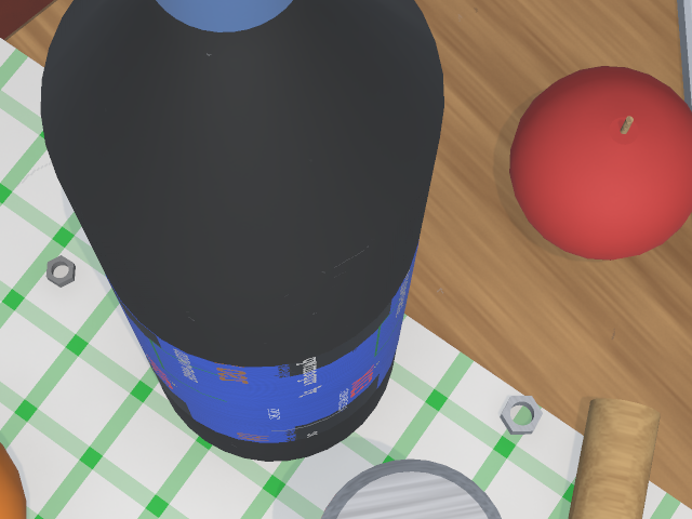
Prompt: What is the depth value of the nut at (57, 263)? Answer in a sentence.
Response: I'd estimate 0.557 m.

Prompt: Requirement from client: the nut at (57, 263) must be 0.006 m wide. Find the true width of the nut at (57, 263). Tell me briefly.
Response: Approximately 0.011 m.

